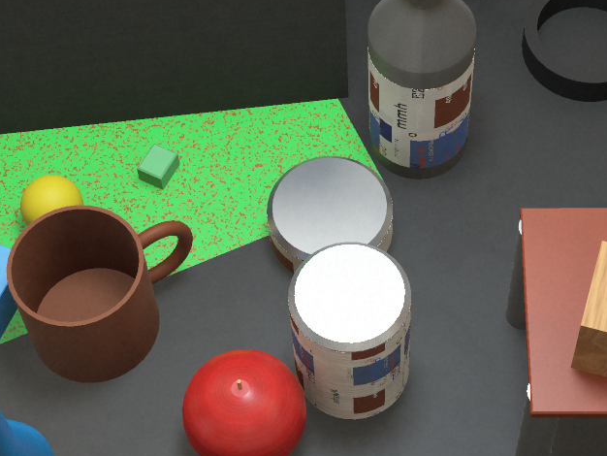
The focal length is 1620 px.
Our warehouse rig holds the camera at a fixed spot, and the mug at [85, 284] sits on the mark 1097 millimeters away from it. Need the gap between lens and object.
1097 millimeters.
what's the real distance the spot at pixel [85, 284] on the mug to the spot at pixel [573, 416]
357 millimeters.
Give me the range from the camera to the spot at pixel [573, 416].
917 millimeters.
